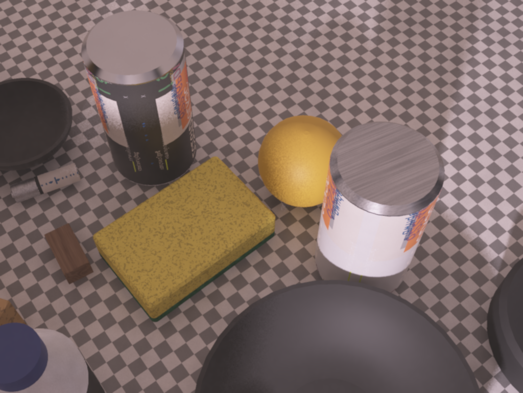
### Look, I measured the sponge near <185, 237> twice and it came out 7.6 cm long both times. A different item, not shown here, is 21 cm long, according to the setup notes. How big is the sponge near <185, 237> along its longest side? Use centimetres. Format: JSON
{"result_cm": 7.6}

